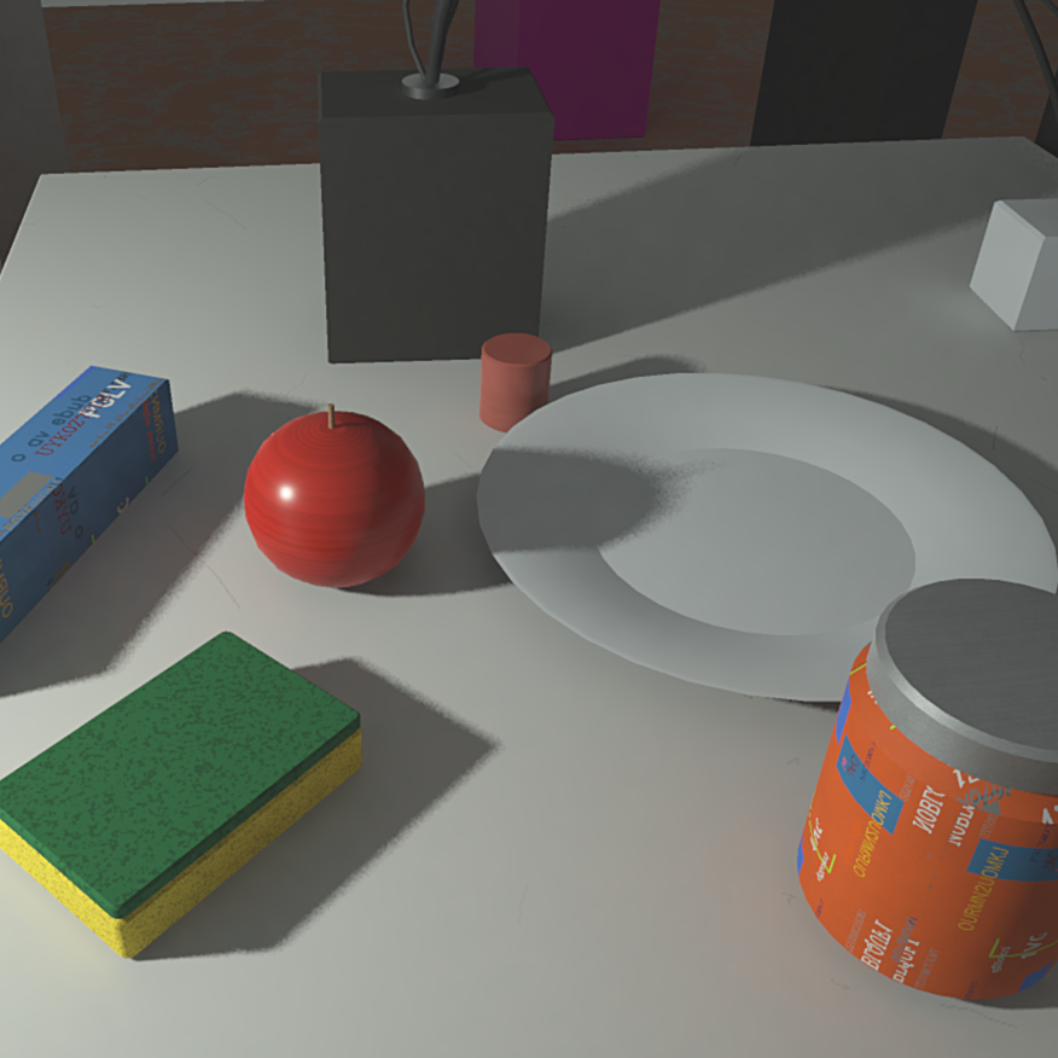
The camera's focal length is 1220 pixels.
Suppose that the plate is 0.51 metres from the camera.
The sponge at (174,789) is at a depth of 0.37 metres.
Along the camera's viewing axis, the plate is 0.51 metres out.
